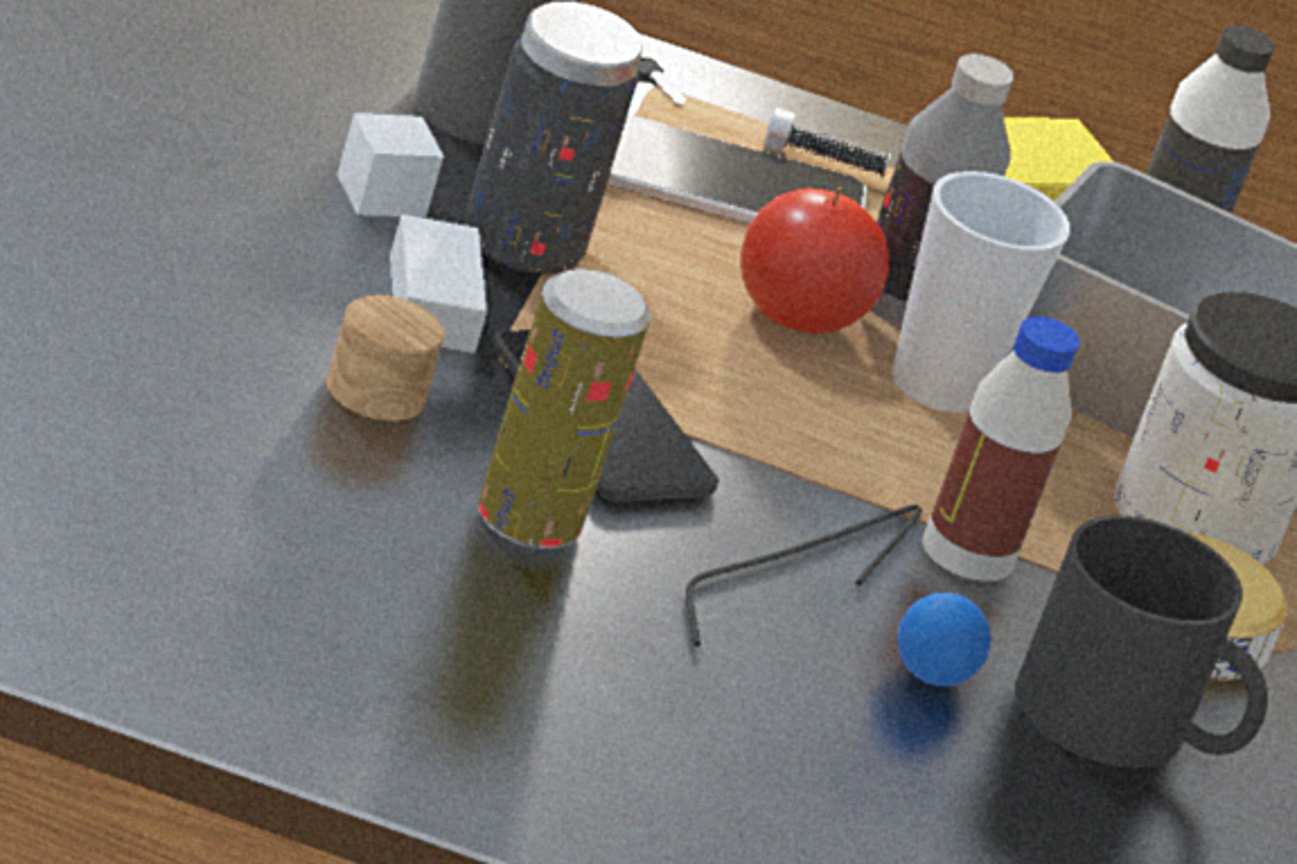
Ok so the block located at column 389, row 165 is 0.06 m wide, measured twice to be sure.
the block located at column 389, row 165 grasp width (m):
0.06
